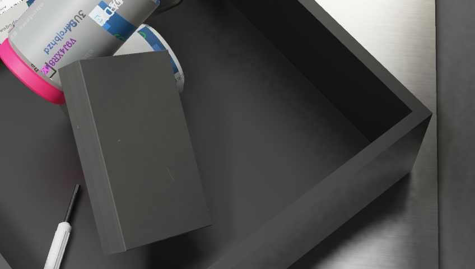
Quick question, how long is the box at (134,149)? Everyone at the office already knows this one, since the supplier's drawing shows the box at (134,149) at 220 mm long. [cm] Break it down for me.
True span = 22.0 cm (as stated)
No estimate is needed, so the answer is 22.0 cm.
